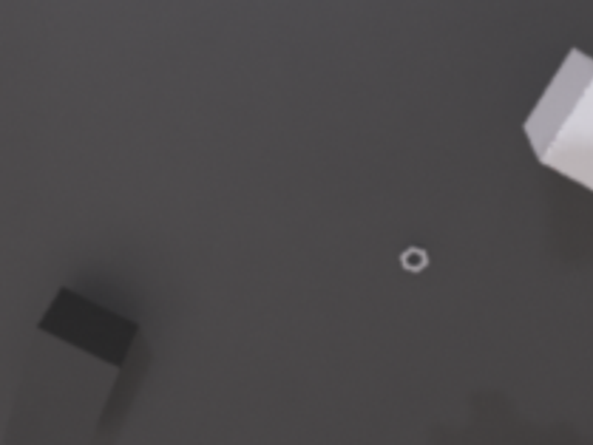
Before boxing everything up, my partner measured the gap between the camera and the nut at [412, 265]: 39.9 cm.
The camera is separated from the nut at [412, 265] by 39.9 cm.
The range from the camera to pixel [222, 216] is 40.3 cm.
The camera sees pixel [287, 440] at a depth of 47.2 cm.
